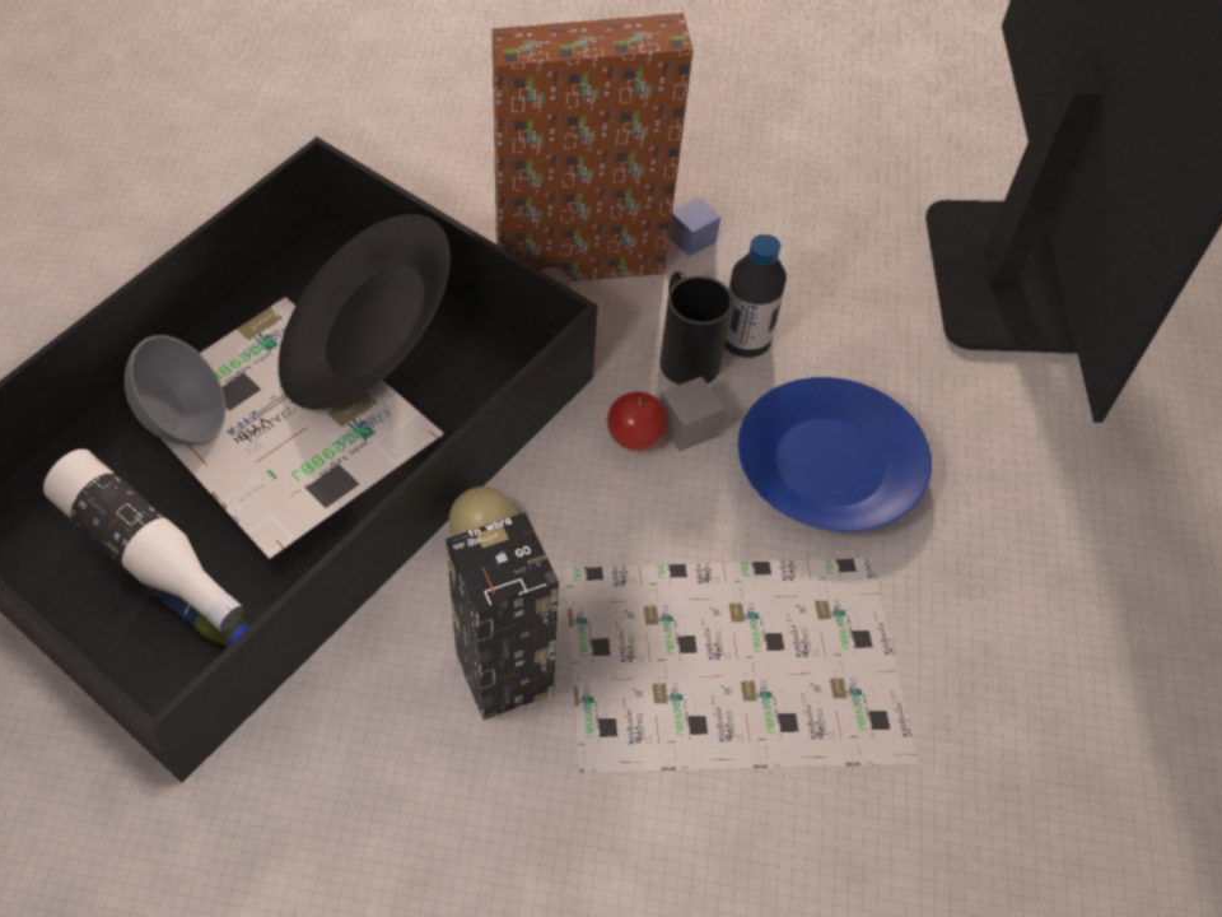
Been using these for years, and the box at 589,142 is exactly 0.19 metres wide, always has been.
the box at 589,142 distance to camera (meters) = 1.36
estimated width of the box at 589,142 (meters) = 0.19
